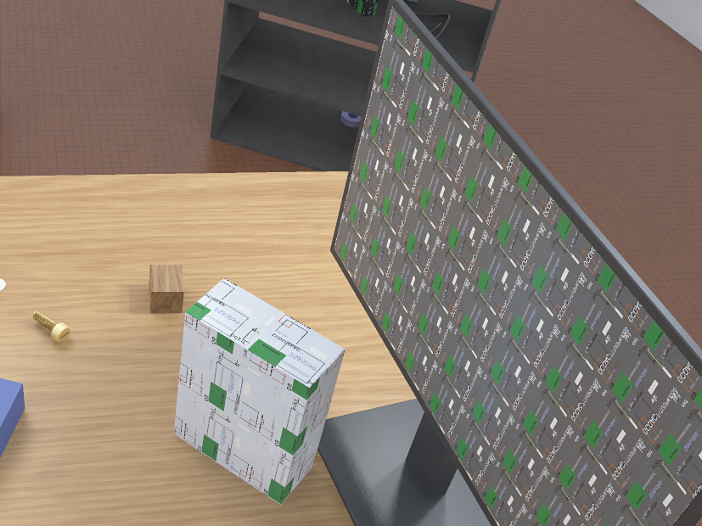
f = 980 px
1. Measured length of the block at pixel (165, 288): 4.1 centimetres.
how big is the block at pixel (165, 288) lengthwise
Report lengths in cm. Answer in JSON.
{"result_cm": 4.1}
